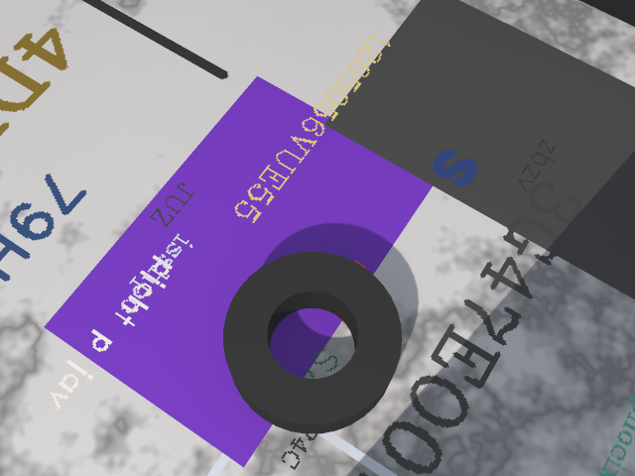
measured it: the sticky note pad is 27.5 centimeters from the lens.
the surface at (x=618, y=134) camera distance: 31.6 centimeters
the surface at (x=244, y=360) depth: 25.2 centimeters
